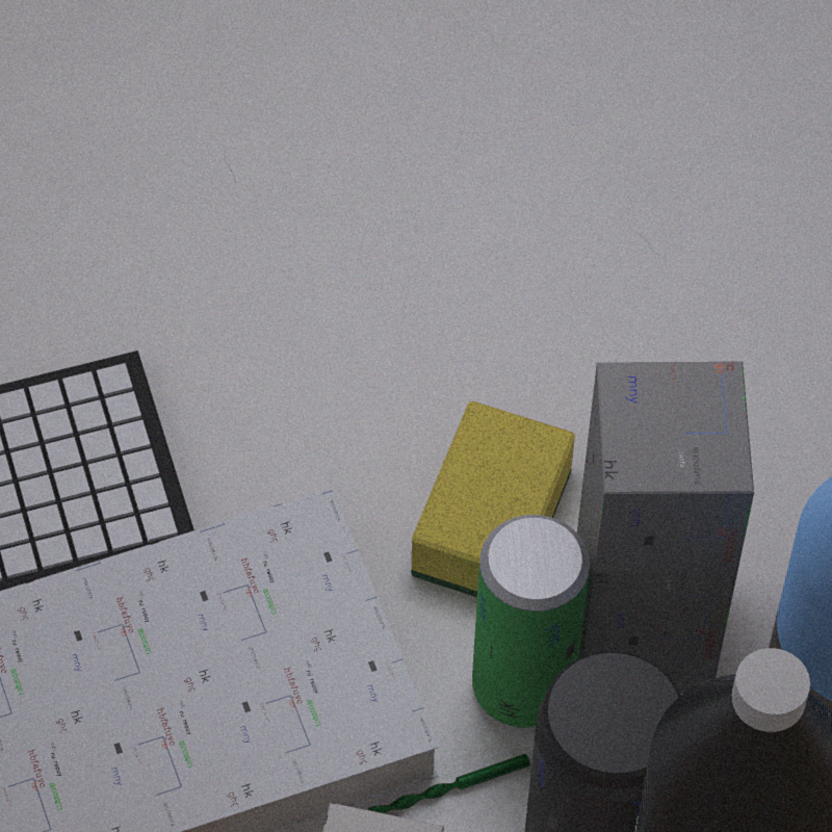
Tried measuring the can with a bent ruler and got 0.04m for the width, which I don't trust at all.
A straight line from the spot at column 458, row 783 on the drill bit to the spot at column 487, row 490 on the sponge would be 0.16m long.
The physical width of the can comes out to 0.05m.
